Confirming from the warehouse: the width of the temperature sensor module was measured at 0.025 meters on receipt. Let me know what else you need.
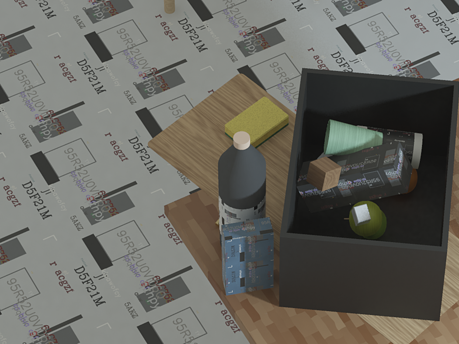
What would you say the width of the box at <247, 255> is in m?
approximately 0.1 meters
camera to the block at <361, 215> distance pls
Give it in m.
approximately 4.13 meters
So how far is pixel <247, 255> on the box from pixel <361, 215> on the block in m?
approximately 0.22 meters
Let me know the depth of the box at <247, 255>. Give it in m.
approximately 4.11 meters
